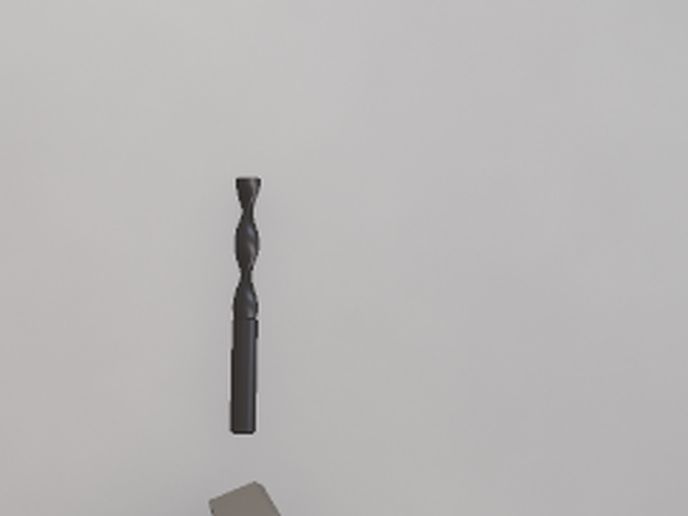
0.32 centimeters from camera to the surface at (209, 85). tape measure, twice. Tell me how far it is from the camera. It looks closer to 22.9 centimeters, so I'd double-check that 0.32 centimeters.
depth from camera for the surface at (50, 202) About 21.4 centimeters.
